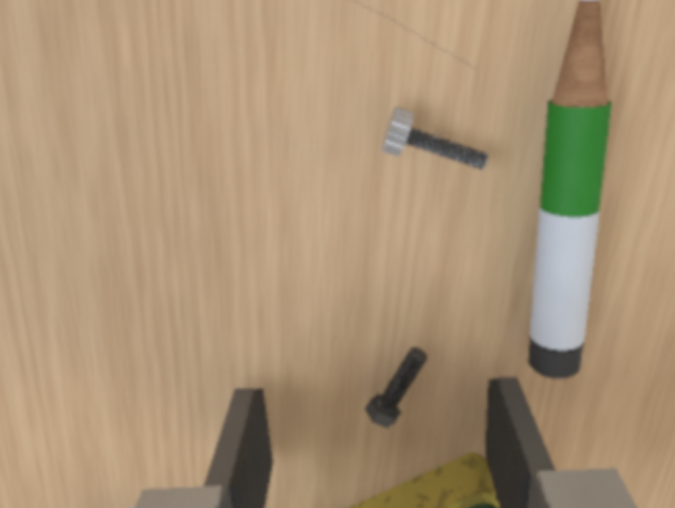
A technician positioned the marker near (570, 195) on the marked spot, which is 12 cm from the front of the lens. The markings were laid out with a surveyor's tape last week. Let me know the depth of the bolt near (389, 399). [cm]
Depth: 15 centimeters.
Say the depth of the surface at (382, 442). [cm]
It's 16.3 centimeters away.
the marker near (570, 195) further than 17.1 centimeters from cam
nope
